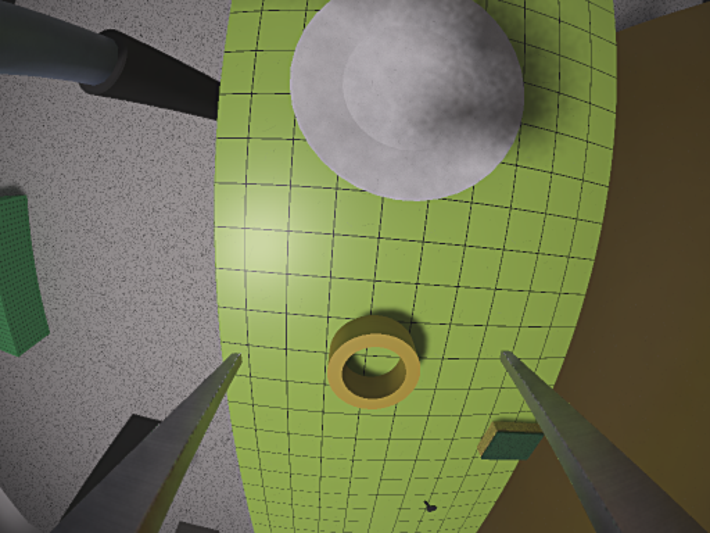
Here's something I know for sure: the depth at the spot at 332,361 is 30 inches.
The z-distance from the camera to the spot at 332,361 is 30 inches.
